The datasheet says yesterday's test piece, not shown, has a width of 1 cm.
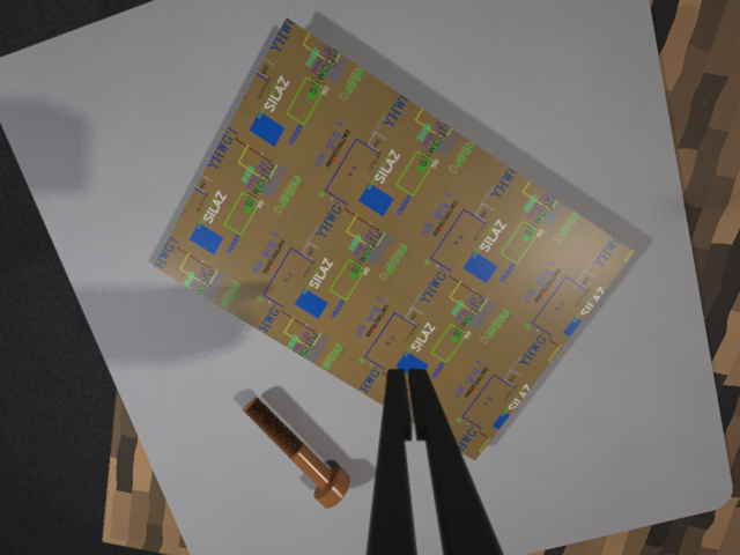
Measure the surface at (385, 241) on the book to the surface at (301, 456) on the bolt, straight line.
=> 13.7 cm
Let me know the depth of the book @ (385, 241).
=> 20.2 cm
